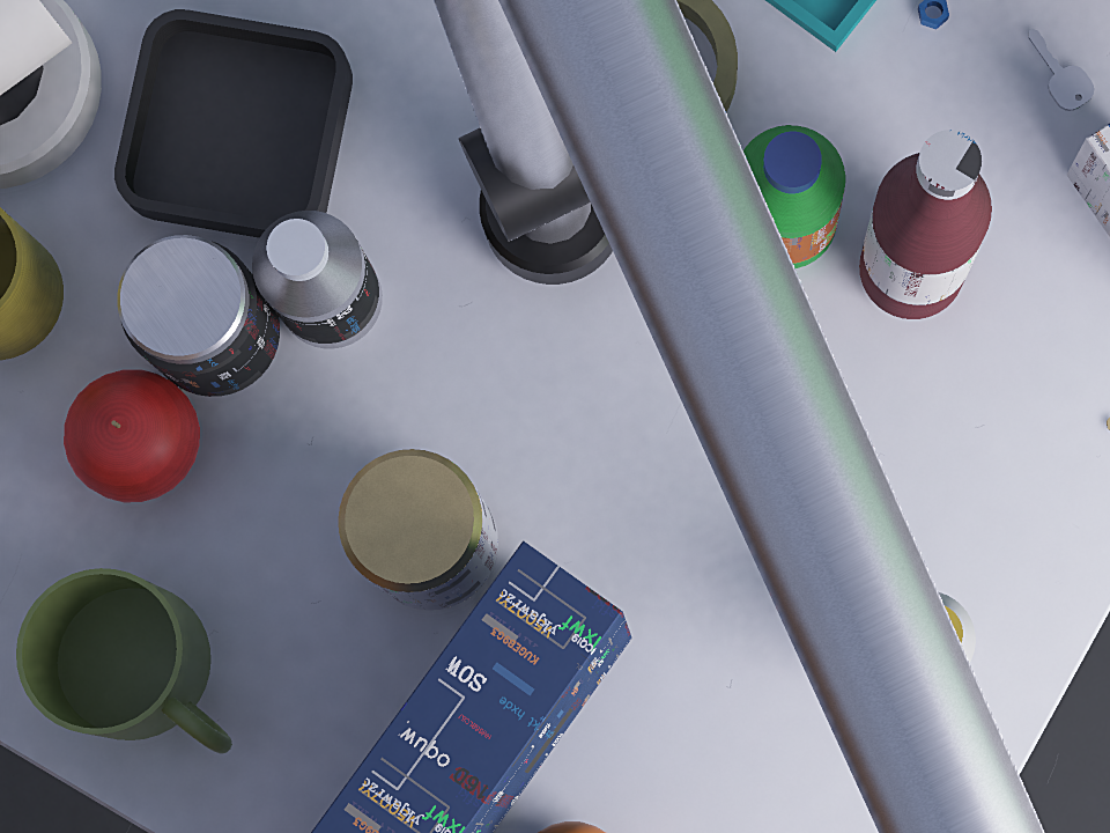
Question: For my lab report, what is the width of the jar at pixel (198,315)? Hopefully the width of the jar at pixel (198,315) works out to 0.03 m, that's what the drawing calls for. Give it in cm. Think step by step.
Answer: Distance from the camera ≈ 134.6 cm
Edges: (150, 363), (246, 267)
Size in pixels = sqrt((246 - 150)^2 + (363 - 267)^2) = 136 px
Focal length ≈ 2580 px
Physical size = distance from the camera * size in pixels / focal length = 134.6 * 136 / 2580 = 7.1 cm
